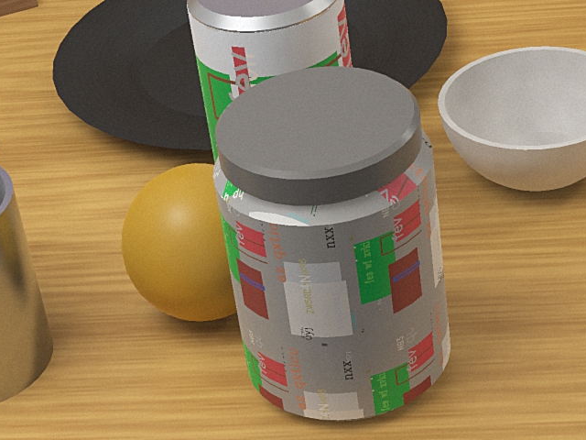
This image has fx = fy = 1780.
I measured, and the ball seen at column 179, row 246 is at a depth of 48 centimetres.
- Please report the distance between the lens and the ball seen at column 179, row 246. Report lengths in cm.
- 48 centimetres.
